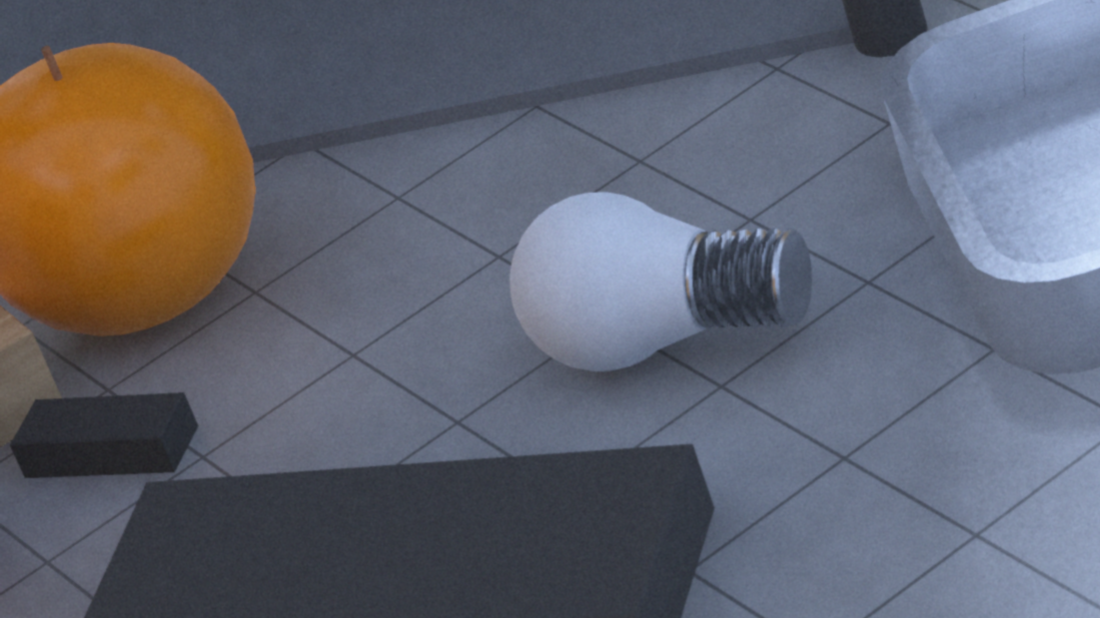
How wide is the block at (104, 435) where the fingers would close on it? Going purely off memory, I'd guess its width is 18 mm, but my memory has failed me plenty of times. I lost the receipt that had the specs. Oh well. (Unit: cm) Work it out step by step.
Depth ≈ 114.7 cm
Endpoints: (102, 397), (106, 475)
Apparent size = √((106 - 102)² + (475 - 397)²) = 78 px
Focal length ≈ 4240 px
Physical size = depth · apparent size / focal length = 114.7 · 78 / 4240 = 2.1 cm
